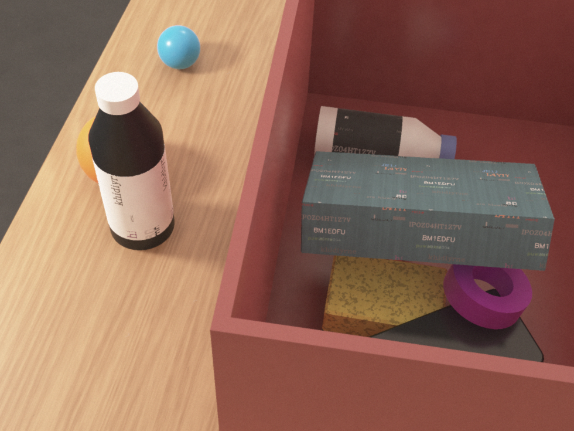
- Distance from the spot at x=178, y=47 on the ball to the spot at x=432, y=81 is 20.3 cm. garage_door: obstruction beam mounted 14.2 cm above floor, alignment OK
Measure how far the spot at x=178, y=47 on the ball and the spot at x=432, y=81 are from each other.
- It comes to 20.3 cm.
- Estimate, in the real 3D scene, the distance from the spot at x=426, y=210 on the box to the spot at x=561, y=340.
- 15.8 cm
